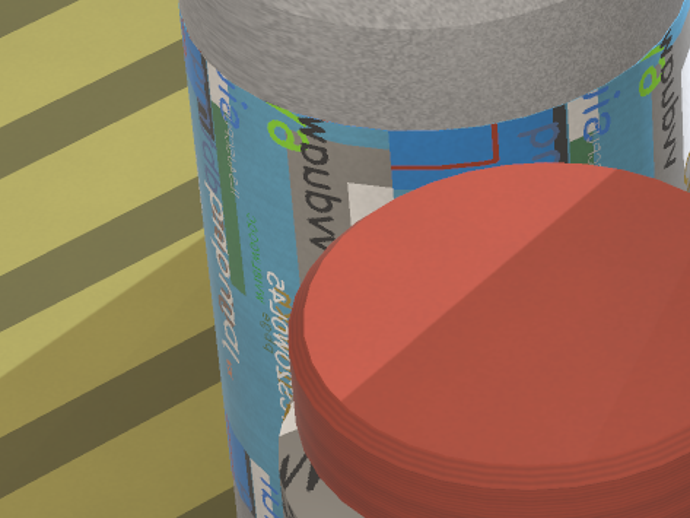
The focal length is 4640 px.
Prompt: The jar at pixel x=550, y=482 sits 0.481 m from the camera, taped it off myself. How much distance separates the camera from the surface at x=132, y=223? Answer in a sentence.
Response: The camera is 0.679 m from the surface at x=132, y=223.

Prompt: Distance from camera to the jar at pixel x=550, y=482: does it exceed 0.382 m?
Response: Yes.

